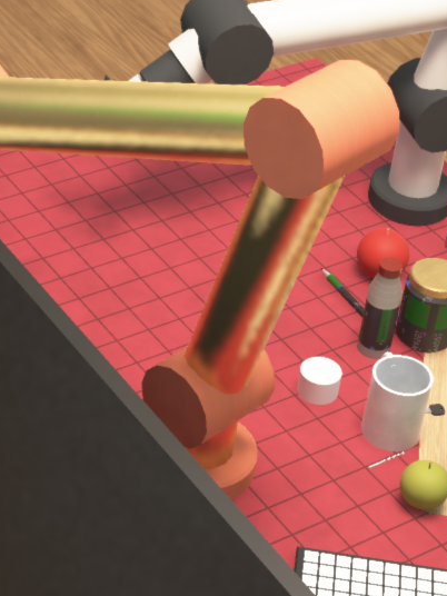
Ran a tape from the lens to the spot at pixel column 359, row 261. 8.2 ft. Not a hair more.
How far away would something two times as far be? It works out to 16.4 ft.
